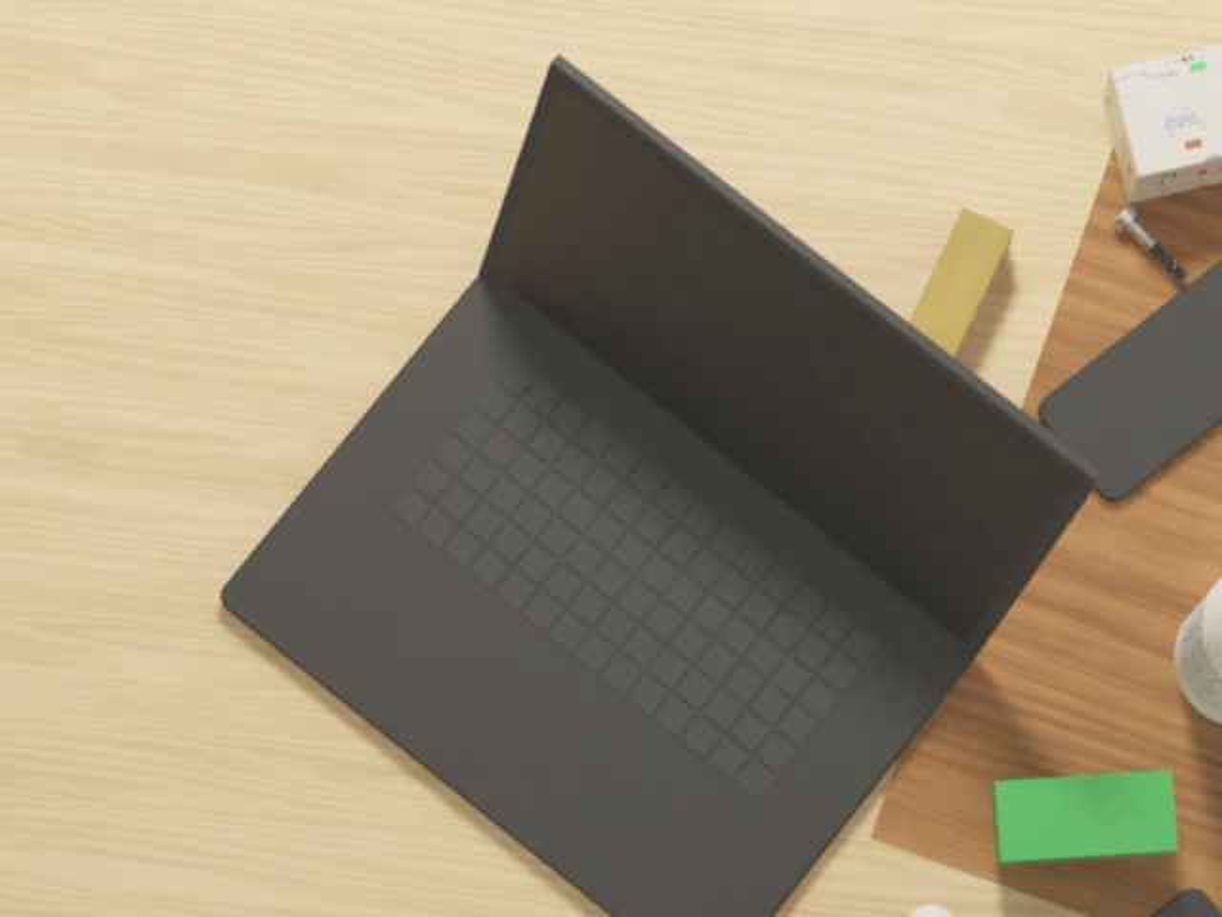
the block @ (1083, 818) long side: 10 cm
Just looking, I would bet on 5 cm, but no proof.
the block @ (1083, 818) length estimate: 10 cm
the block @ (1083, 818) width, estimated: 4 cm
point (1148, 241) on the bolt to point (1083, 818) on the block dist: 34 cm
